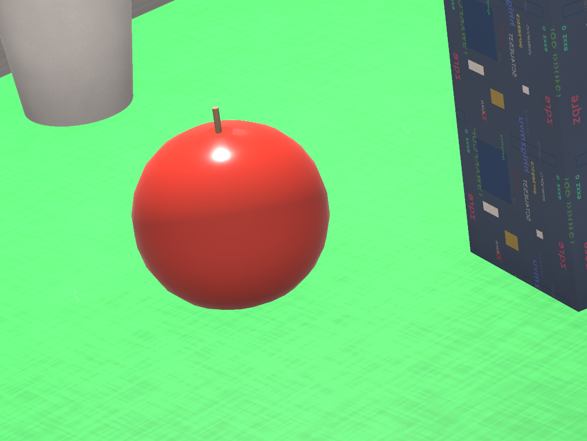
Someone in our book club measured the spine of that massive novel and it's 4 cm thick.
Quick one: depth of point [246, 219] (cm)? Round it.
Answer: 114
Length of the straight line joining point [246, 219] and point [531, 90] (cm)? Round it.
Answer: 12
